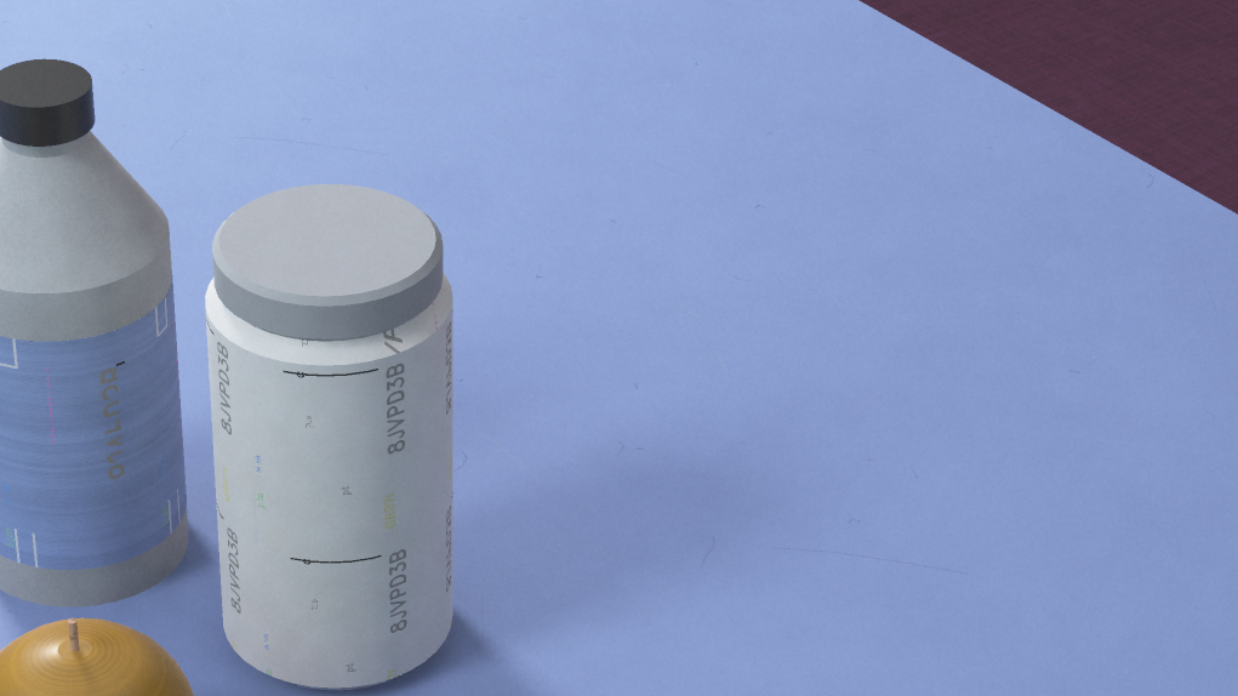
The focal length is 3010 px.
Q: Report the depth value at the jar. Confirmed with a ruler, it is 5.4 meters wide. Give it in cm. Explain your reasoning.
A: 5.4 meters can't be right, so I'll go by the picture.
Physical size: about 7.1 cm
Edges: (212, 437), (451, 437)
Size in the image = 451 - 212 = 239 px
Depth = focal length * physical size / size in the image = 3010 * 7.1 / 239 = 89.4 cm
